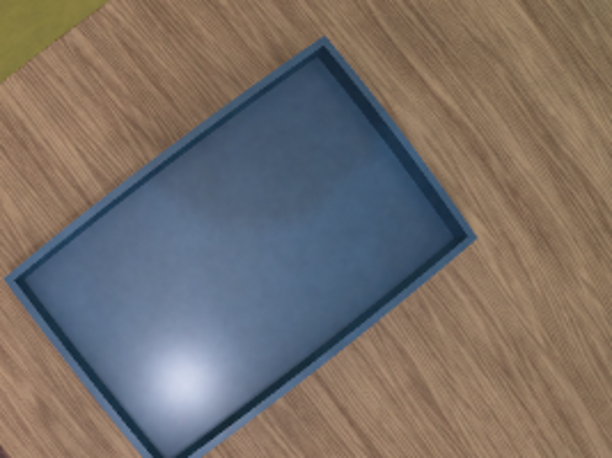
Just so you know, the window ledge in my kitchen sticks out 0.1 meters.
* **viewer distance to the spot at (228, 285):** 0.439 meters.
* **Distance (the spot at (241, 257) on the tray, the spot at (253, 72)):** 0.135 meters.
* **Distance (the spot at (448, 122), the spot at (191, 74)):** 0.194 meters.
